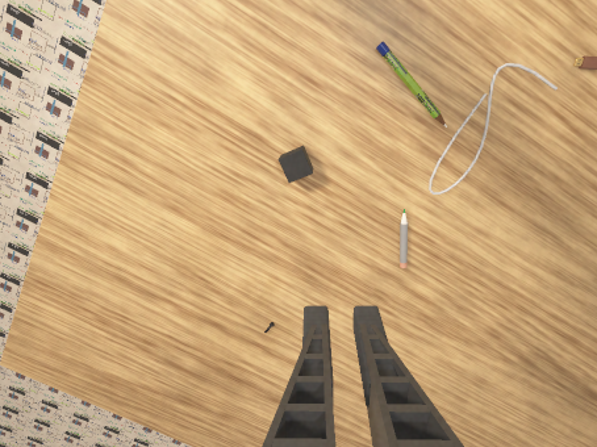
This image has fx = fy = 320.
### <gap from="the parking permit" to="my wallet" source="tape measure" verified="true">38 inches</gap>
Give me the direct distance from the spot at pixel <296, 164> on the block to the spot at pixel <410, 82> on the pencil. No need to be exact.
roughly 6 inches

